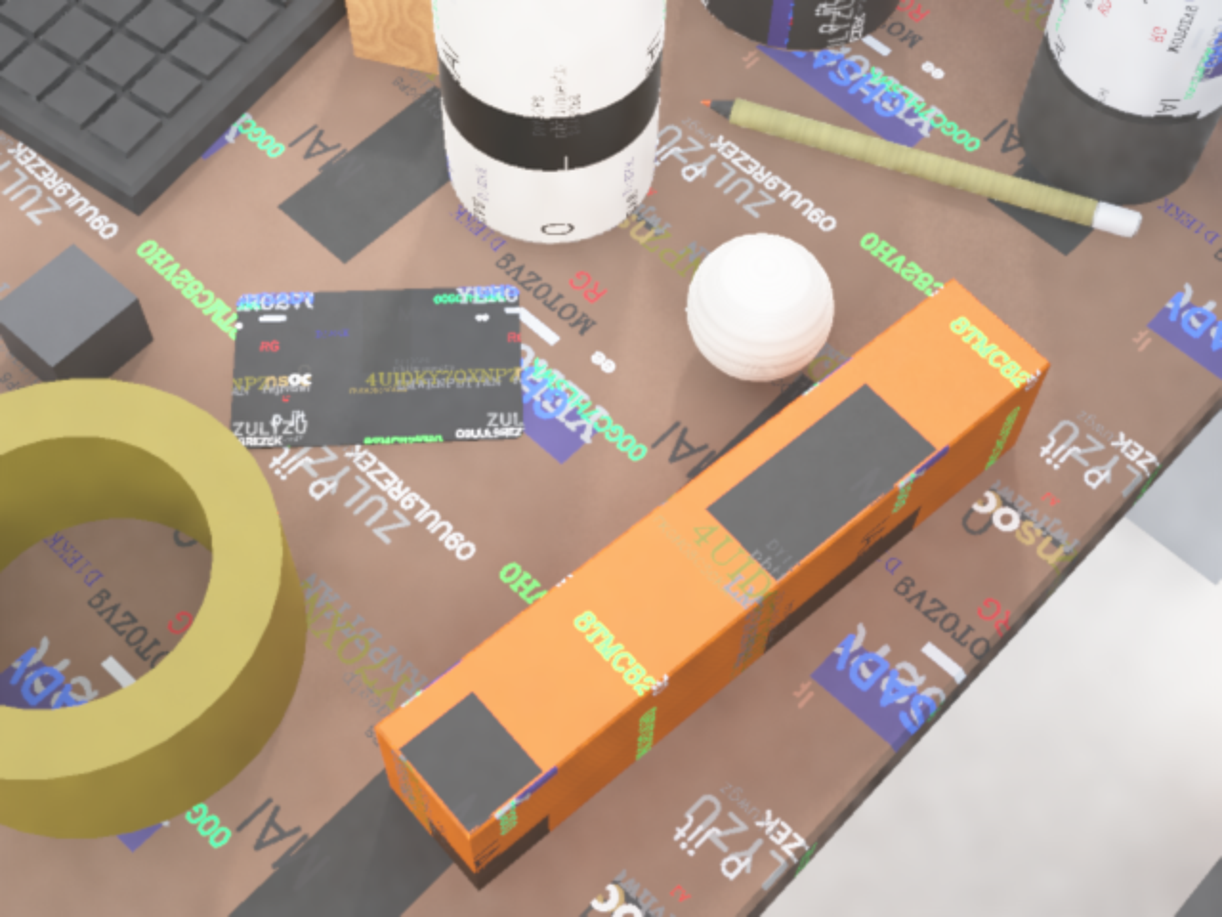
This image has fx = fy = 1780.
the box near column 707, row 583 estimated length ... 21cm
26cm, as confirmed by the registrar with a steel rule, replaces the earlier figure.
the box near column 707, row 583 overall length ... 26cm
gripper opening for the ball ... 5cm
